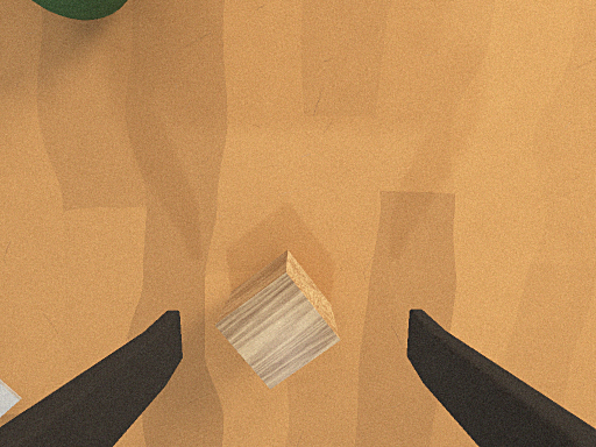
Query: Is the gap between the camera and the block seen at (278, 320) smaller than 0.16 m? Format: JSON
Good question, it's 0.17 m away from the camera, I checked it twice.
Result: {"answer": false}
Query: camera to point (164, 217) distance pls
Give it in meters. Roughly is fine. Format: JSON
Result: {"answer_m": 0.21}
